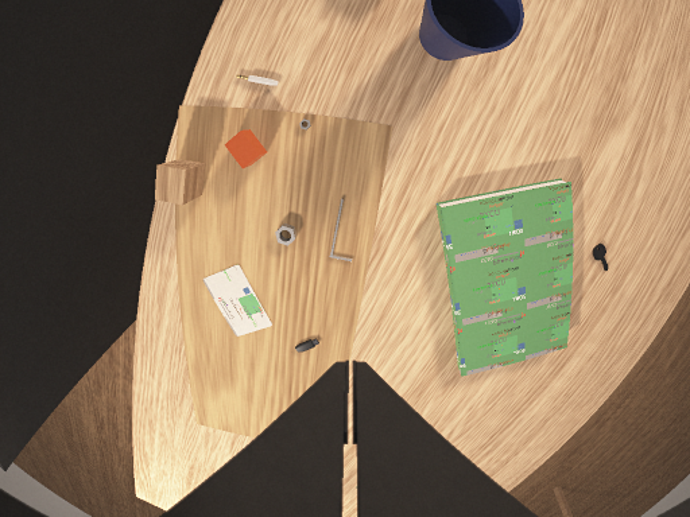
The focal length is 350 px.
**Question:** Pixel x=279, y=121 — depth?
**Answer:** about 32.4 centimetres

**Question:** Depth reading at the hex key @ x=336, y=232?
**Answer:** about 36.2 centimetres

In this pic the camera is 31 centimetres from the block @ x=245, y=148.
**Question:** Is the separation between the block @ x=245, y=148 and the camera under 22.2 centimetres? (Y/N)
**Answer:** N

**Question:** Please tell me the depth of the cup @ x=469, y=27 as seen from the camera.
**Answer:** about 26.9 centimetres

